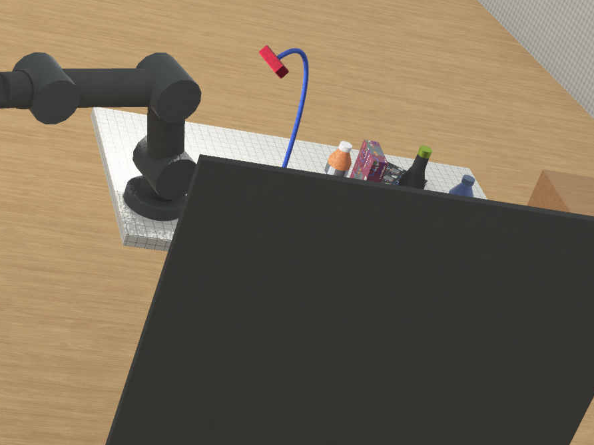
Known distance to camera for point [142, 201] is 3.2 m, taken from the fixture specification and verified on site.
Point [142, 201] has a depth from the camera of 3.2 m.
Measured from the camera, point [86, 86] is 3.02 m away.
